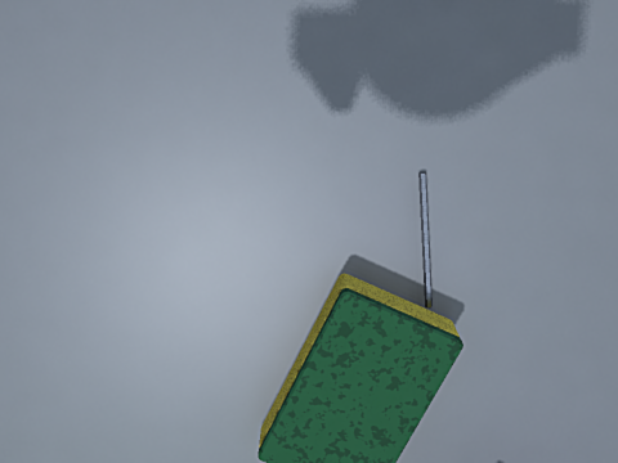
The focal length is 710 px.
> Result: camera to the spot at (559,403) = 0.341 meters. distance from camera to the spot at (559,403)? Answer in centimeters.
34.1cm
